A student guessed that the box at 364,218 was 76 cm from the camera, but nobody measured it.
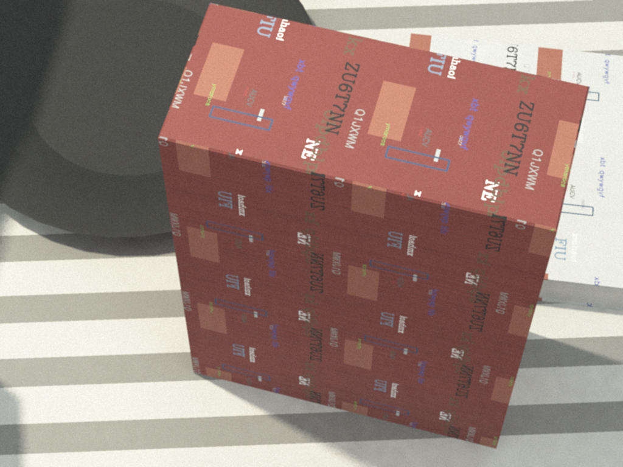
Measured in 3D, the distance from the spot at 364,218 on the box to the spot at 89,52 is 31 cm.
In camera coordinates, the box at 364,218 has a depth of 58.4 cm.
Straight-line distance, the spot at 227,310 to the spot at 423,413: 10.8 cm.
